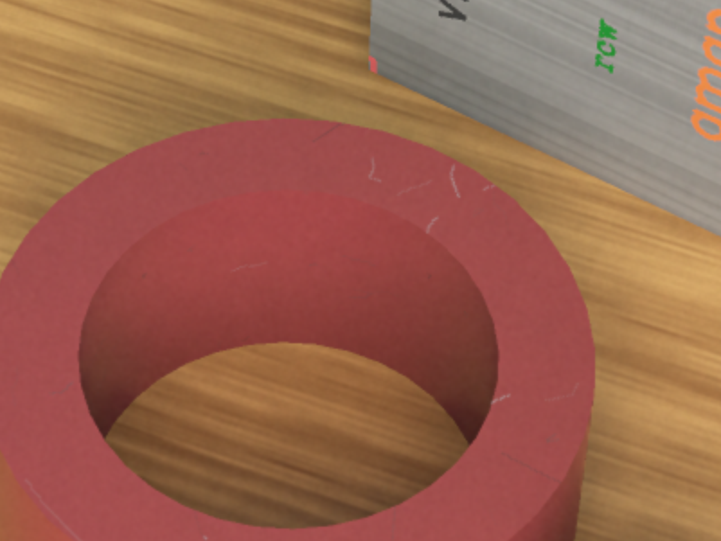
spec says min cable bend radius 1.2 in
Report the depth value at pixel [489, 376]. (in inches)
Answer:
26.2
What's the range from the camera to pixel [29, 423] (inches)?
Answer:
25.1
